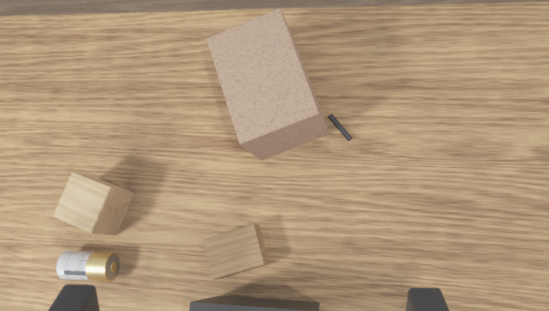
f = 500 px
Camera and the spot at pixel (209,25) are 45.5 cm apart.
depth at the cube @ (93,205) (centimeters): 40.2
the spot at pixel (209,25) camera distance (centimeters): 45.5
